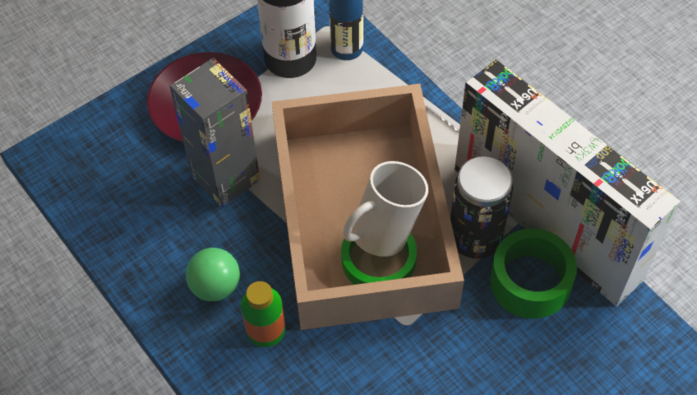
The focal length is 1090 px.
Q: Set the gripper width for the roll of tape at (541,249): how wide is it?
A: My estimate is 0.1m.
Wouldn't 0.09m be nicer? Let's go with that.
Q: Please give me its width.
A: My estimate is 0.1m.
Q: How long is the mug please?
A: It comes to about 0.12m.
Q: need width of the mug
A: About 0.07m.
